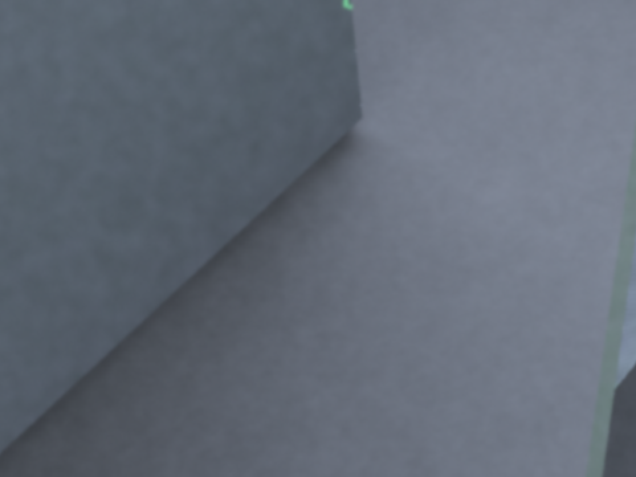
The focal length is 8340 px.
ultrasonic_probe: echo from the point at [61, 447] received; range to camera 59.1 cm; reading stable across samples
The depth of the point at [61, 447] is 59.1 cm.
